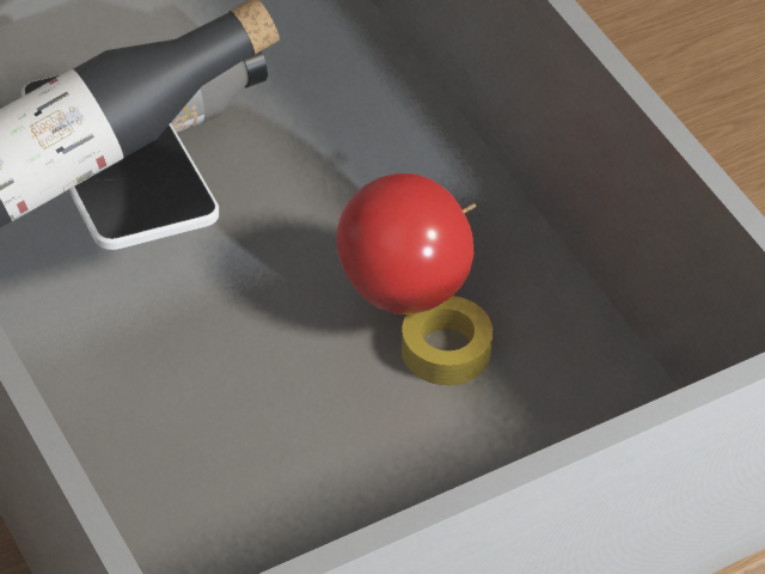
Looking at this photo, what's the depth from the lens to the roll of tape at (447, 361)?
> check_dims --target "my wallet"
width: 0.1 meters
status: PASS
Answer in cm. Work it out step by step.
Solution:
Actual size ≈ 5.3 cm
Opposite edges: (402, 340), (491, 340)
Size in the image = 491 − 402 = 89 px
Focal length ≈ 2360 px
Depth = focal length × actual size / size in the image = 2360 × 5.3 / 89 = 140.5 cm
